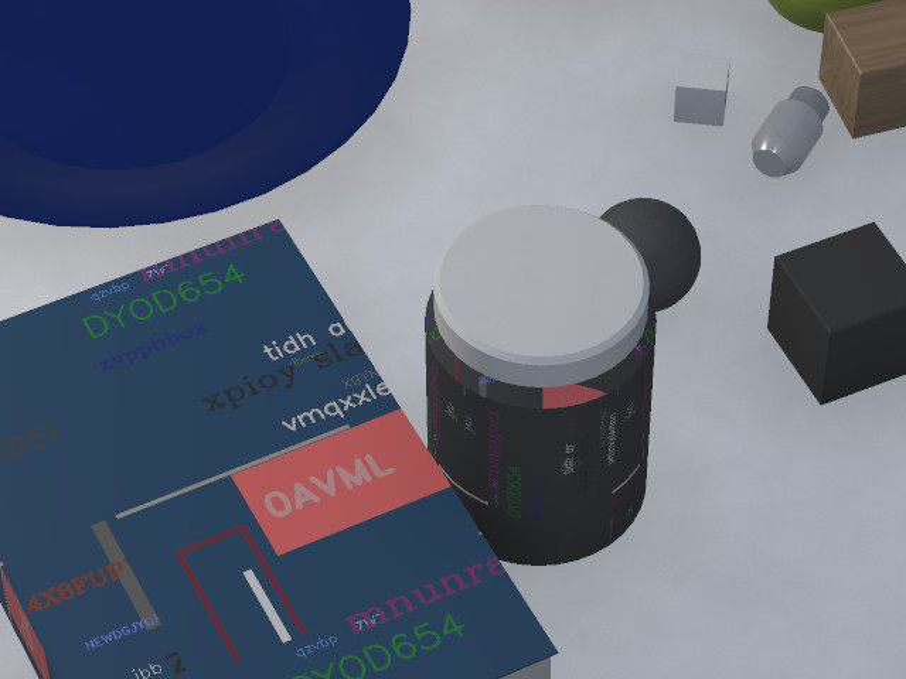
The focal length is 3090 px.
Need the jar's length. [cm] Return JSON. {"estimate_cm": 12.6}
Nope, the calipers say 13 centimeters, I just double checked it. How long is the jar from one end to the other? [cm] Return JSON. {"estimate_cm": 13}
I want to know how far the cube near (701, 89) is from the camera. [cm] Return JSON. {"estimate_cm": 123.5}
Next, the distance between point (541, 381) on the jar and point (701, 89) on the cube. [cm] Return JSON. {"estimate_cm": 24.9}
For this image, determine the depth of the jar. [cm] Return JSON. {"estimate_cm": 102.5}
